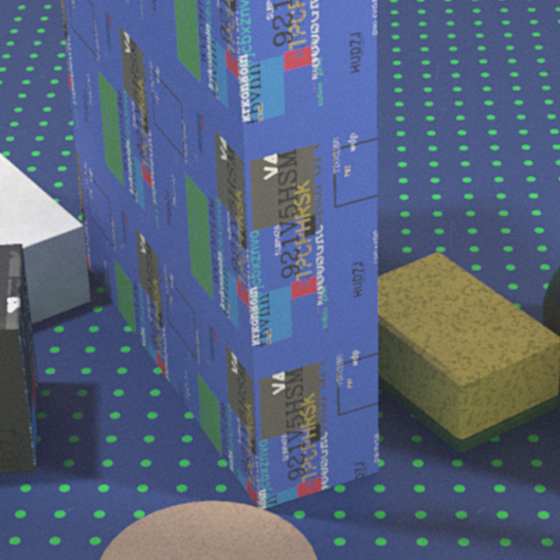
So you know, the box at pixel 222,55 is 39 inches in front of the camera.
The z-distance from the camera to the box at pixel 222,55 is 39 inches.
